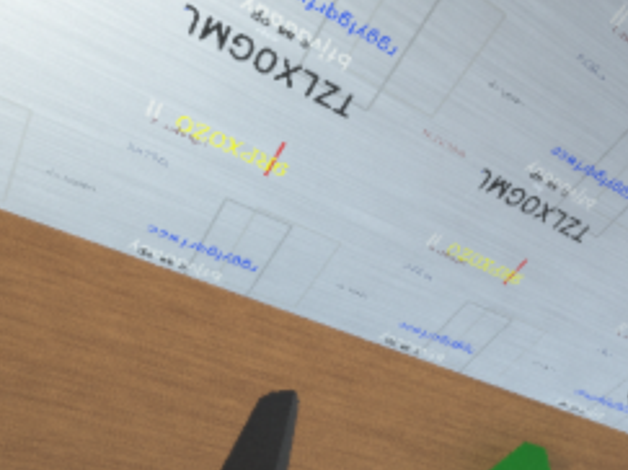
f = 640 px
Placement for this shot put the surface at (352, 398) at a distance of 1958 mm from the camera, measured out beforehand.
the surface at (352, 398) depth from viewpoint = 1958 mm
